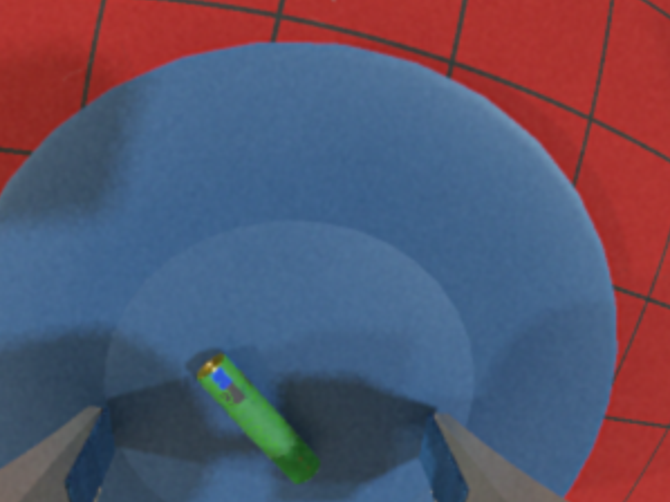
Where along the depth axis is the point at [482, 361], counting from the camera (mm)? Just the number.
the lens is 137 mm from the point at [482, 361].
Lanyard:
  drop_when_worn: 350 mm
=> 137
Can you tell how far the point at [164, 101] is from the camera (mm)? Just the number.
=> 100
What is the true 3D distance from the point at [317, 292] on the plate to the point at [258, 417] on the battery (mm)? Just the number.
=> 36
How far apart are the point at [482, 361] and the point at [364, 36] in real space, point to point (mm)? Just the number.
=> 93
